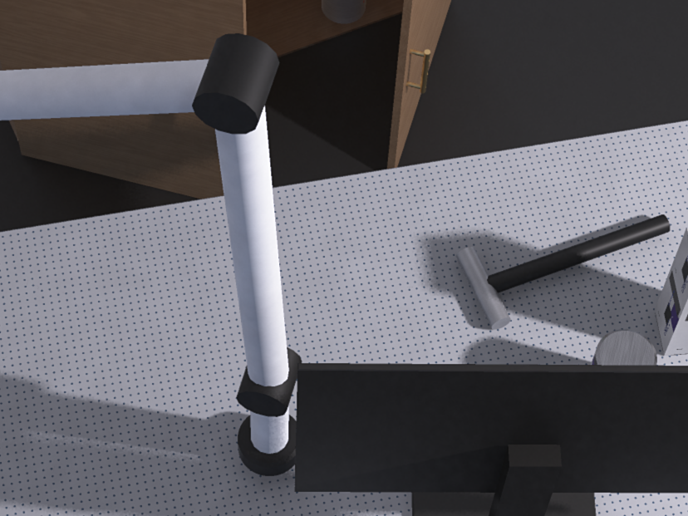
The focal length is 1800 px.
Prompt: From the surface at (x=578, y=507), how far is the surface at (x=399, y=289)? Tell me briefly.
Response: Roughly 36 centimetres in a straight line.

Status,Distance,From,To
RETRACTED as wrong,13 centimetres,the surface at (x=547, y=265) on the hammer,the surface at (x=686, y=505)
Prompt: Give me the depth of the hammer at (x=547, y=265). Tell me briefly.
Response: 230 centimetres from the camera.

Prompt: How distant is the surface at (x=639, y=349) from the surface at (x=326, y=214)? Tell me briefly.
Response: I'd say 46 centimetres.

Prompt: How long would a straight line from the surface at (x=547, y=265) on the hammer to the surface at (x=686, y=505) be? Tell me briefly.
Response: Close to 35 centimetres.

